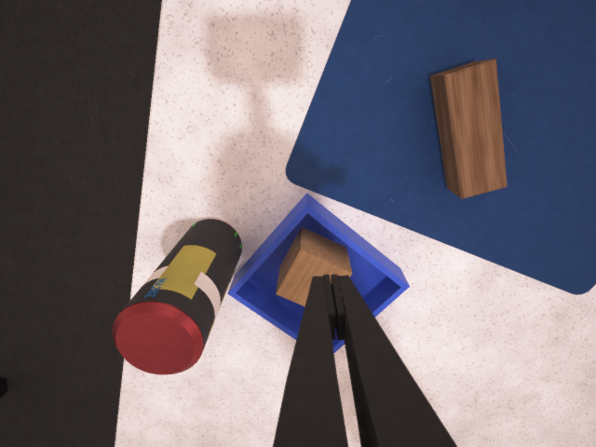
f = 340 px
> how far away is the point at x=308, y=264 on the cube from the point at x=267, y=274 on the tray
Estimated: 7.1 centimeters.
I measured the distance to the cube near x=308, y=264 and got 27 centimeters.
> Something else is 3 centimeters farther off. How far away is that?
Going by the figure you gave, it's 30 centimeters.
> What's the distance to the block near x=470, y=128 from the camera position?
Depth: 24.2 centimeters.
